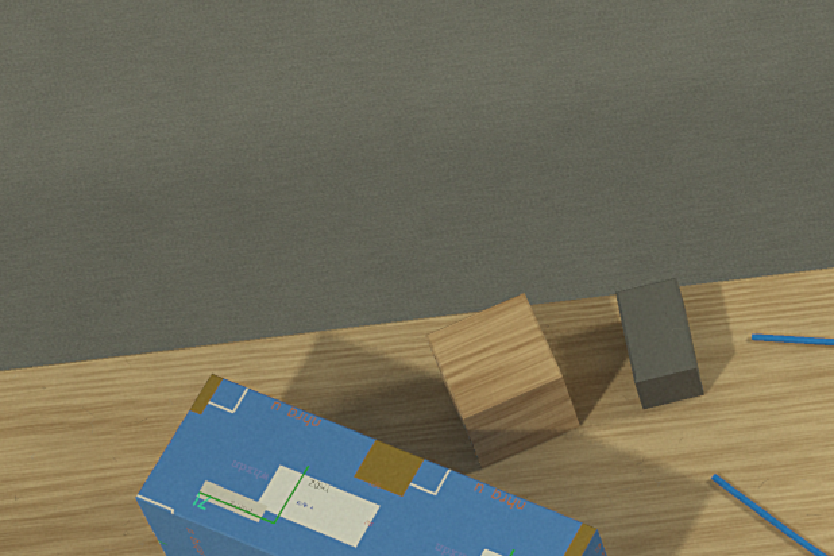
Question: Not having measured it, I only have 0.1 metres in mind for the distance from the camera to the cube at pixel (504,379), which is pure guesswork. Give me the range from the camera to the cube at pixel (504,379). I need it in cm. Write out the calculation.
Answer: Real size: about 4.8 cm
Edge pixels: (453, 401), (554, 358)
Size in the image = sqrt((554 - 453)^2 + (401 - 358)^2) = 110 px
Focal length: about 4730 px
Depth = focal length * real size / size in the image = 4730 * 4.8 / 110 = 206.4 cm
